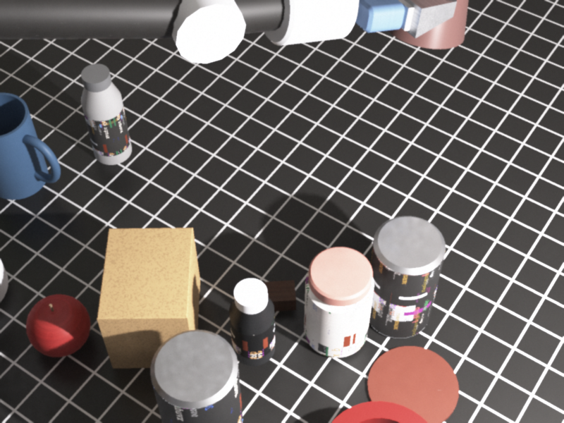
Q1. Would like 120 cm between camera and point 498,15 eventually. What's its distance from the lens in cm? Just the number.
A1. 119.5

